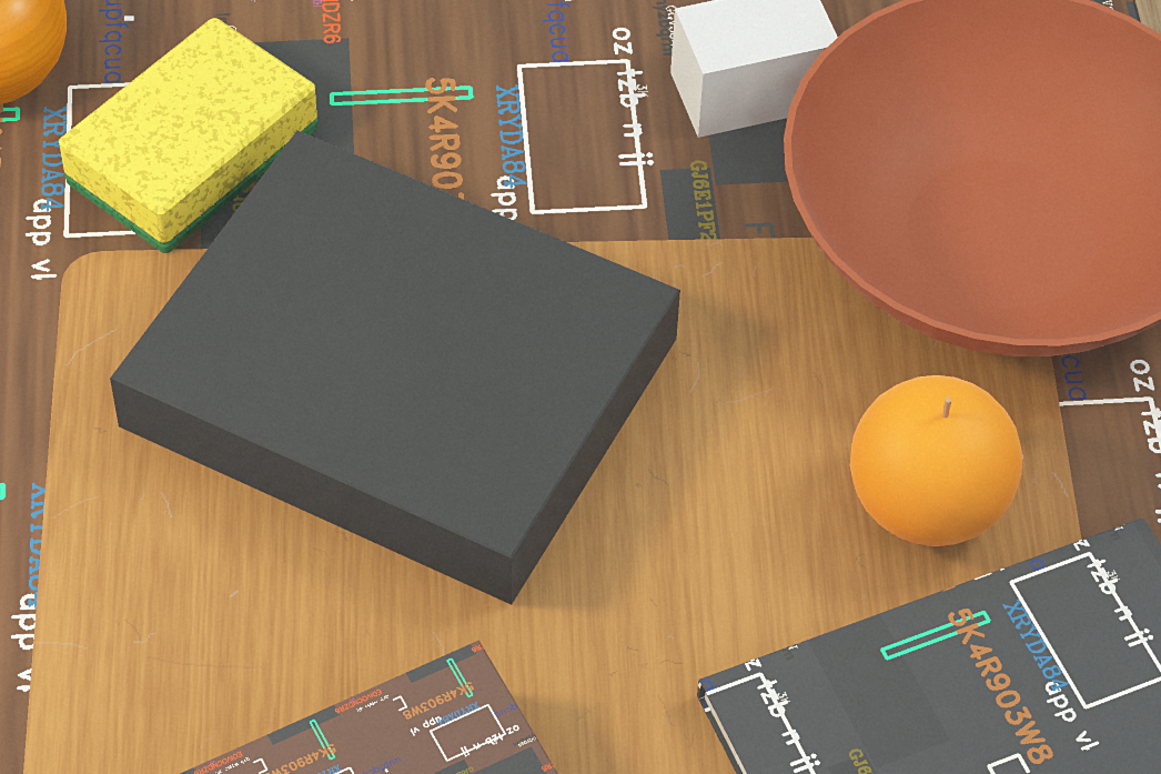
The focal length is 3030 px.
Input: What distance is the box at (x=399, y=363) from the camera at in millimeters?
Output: 1173 millimetres
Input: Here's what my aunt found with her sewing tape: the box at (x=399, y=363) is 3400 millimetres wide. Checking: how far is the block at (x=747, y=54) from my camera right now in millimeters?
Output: 1265 millimetres
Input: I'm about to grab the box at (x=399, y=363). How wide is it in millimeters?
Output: Roughly 180 millimetres. The 3400 millimetres figure must have the wrong number or unit.
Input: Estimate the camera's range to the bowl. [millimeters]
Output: 1278 millimetres
